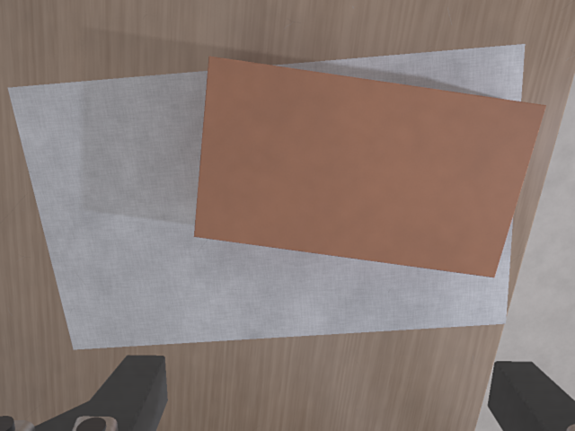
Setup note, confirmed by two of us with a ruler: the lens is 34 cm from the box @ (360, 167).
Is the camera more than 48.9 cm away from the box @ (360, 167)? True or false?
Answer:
false
